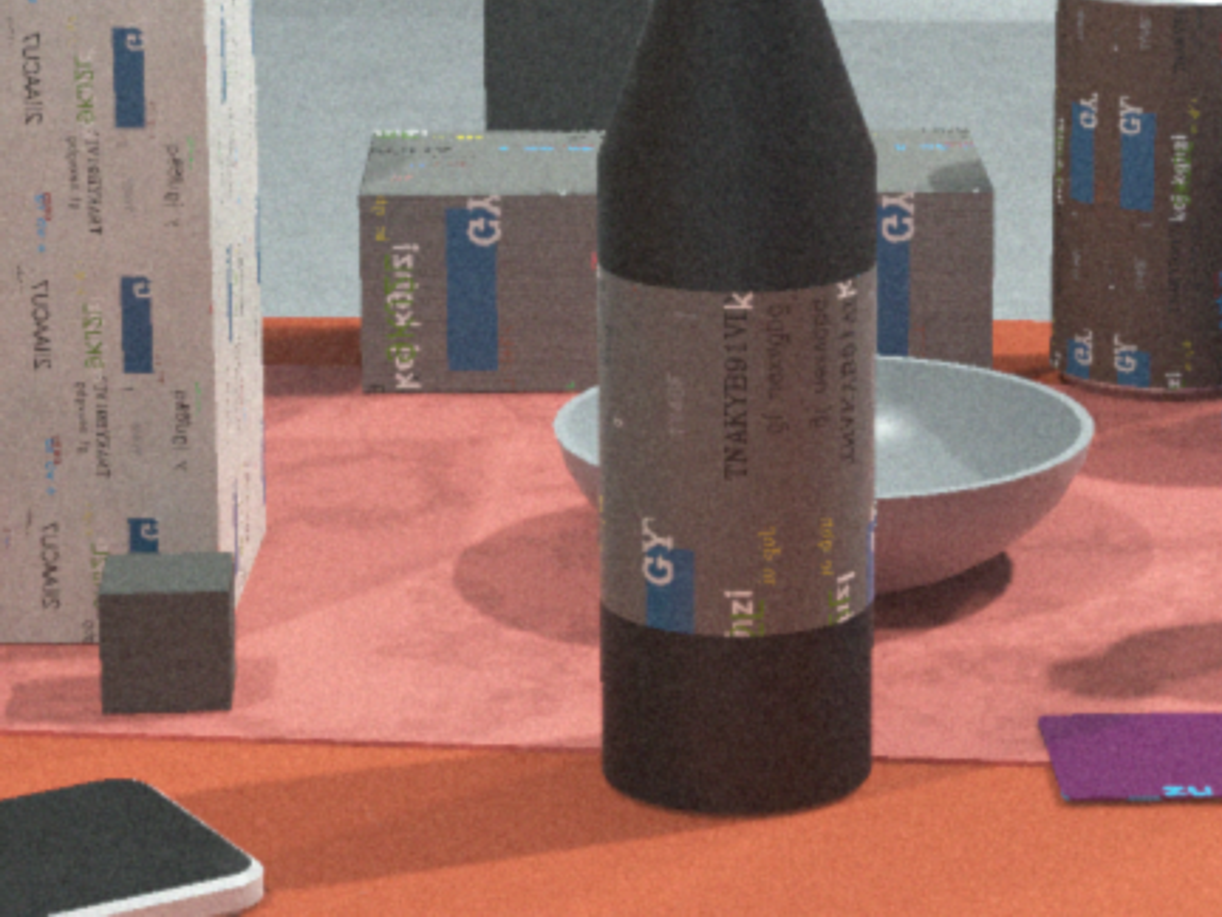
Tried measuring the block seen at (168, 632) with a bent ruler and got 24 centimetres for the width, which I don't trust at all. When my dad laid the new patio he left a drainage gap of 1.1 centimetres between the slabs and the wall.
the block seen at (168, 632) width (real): 3 centimetres
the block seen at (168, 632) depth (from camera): 98.7 centimetres
